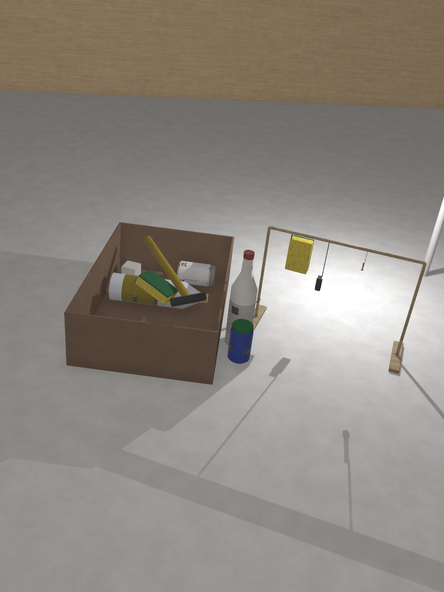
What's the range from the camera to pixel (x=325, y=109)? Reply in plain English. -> Looks like 4.74 m.
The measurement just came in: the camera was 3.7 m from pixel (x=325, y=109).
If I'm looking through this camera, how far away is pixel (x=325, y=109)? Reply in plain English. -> 3.7 m.
